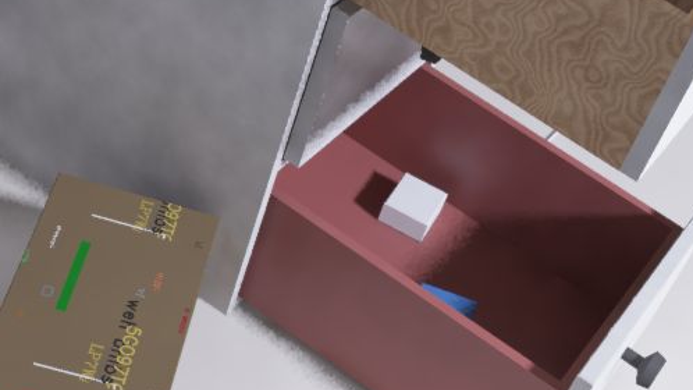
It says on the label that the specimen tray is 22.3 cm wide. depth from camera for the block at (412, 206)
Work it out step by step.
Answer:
Actual span ≈ 3.9 cm
Opposite edges: (390, 195), (434, 218)
Span in pixels = sqrt((434 - 390)^2 + (218 - 195)^2) = 50 px
Focal length ≈ 1450 px
Distance from the camera = focal length * actual span / span in pixels = 1450 * 3.9 / 50 = 113.1 cm
